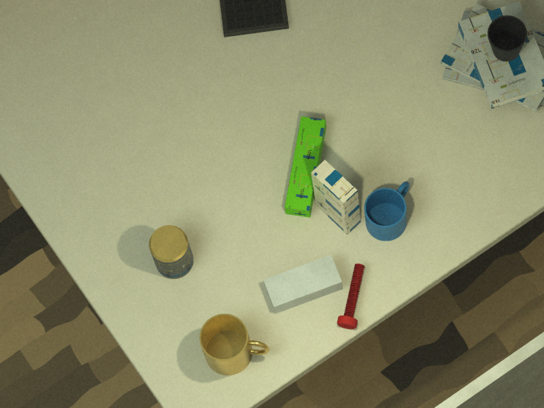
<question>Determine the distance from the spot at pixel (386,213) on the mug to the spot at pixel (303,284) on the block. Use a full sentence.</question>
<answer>The Euclidean distance from the spot at pixel (386,213) on the mug to the spot at pixel (303,284) on the block measures 0.22 metres.</answer>
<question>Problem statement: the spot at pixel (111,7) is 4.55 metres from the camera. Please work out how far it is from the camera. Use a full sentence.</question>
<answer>The z-distance from the camera to the spot at pixel (111,7) is 4.55 metres.</answer>
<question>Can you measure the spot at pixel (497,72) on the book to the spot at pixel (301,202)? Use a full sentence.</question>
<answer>The spot at pixel (497,72) on the book and the spot at pixel (301,202) are 0.46 metres apart.</answer>
